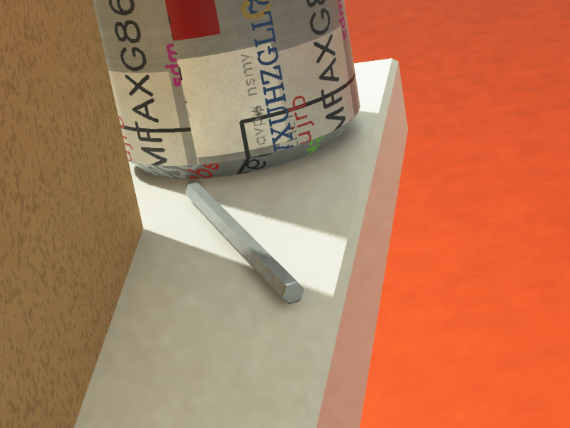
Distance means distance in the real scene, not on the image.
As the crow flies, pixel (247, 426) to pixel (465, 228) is 180.8 centimetres.
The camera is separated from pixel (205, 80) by 33.8 centimetres.
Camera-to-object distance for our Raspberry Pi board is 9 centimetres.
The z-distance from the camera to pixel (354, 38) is 348.9 centimetres.
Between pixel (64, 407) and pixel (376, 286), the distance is 11.7 centimetres.
